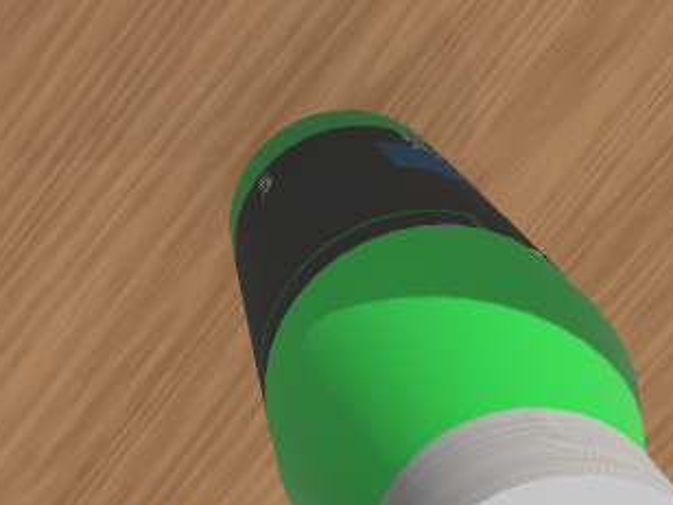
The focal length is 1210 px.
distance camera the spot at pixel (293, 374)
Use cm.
14cm
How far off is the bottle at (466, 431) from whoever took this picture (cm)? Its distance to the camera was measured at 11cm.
11cm
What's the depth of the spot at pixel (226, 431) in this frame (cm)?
23cm
